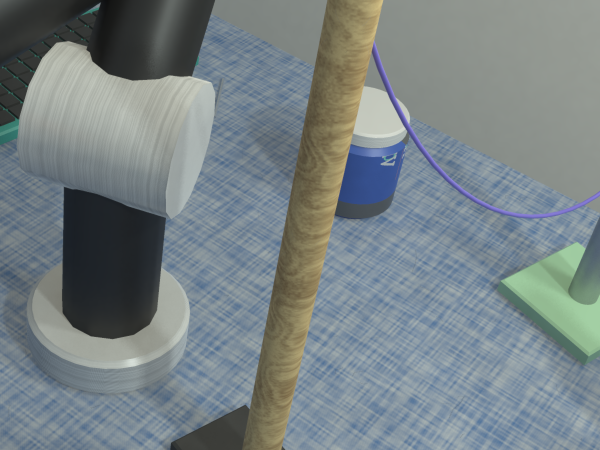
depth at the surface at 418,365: 35 inches
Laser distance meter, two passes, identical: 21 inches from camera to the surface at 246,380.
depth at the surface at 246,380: 21 inches
